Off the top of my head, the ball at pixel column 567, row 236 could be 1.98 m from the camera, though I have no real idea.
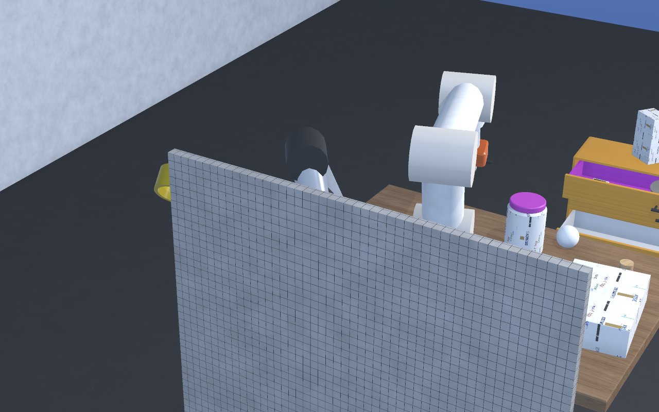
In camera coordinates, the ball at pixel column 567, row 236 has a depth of 2.52 m.
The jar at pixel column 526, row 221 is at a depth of 2.45 m.
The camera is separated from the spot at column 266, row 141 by 5.12 m.
